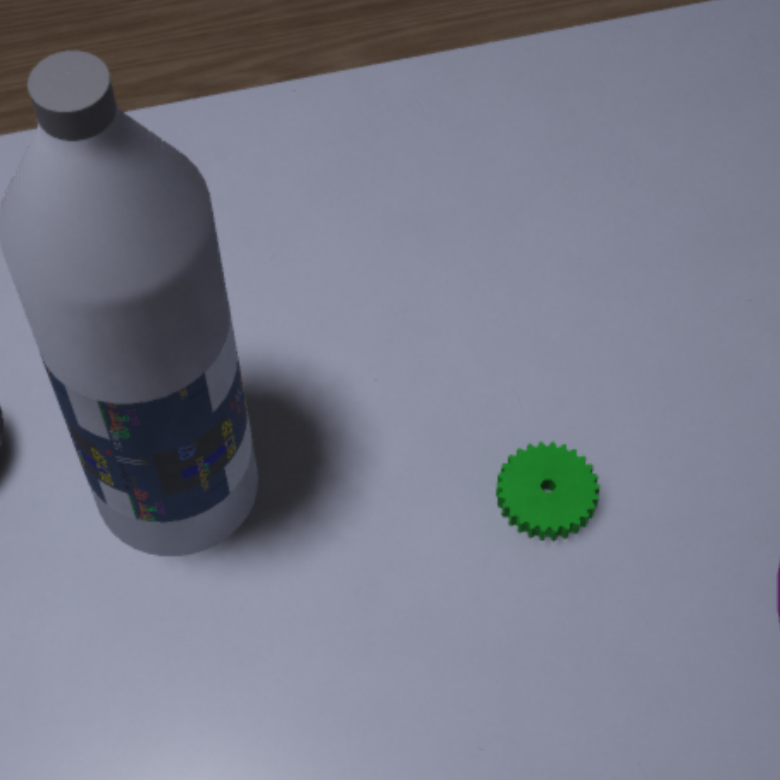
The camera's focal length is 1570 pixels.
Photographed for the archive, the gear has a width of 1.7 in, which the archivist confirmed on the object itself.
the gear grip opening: 1.7 in.
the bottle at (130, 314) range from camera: 20 in.
